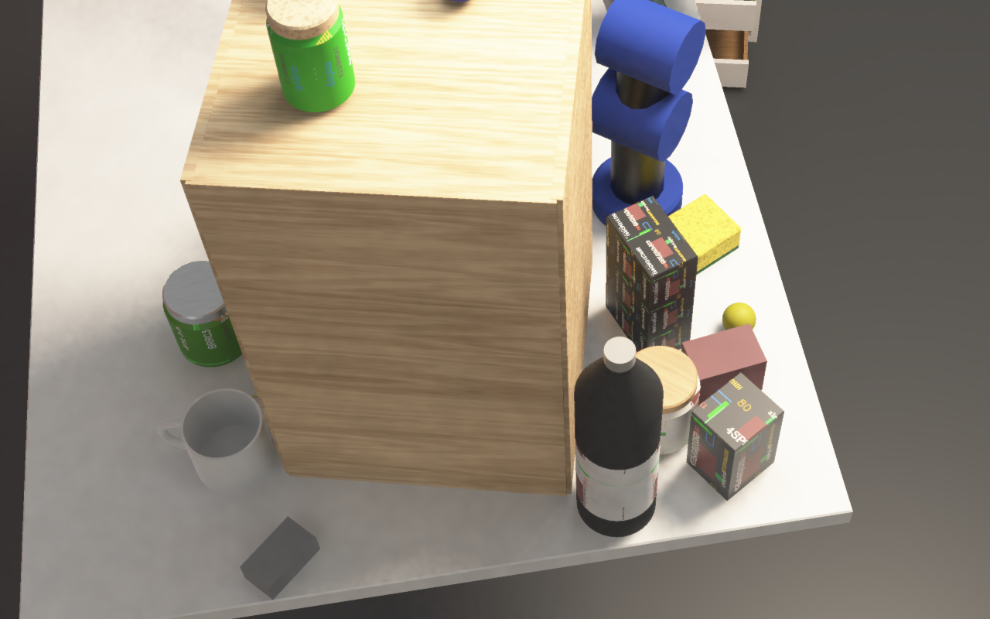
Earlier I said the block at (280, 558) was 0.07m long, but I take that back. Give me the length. 0.08m.
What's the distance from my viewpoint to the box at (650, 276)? 1.63m from the camera.
